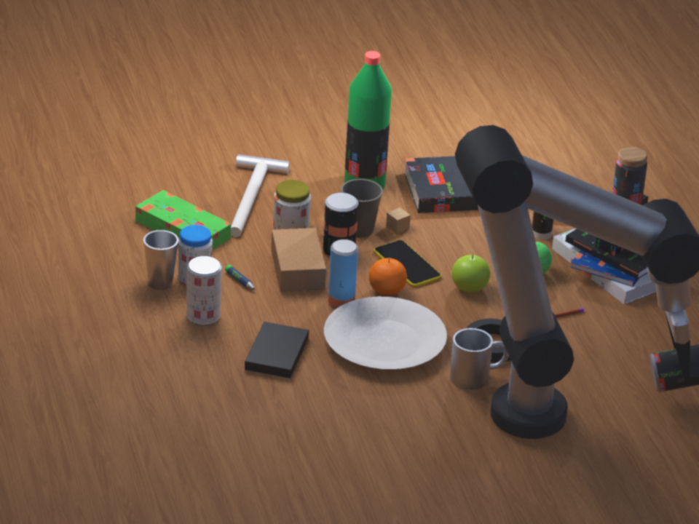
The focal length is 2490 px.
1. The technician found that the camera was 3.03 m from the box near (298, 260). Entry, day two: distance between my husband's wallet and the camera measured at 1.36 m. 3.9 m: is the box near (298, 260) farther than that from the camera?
No
